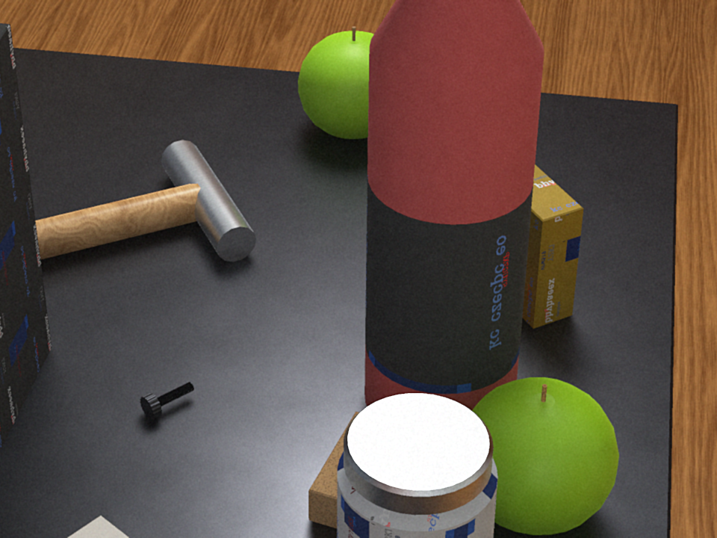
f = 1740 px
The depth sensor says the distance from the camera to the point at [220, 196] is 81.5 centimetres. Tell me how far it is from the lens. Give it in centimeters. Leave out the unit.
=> 81.5
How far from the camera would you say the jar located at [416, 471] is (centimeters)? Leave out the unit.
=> 54
